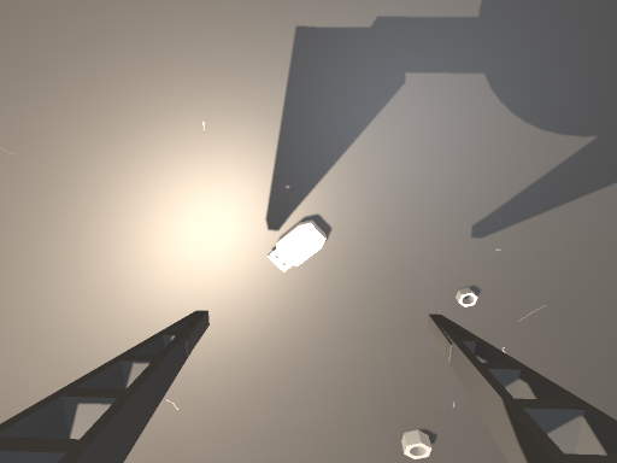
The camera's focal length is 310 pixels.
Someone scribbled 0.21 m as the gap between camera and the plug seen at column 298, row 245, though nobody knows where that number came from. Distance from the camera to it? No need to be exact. 0.17 m.
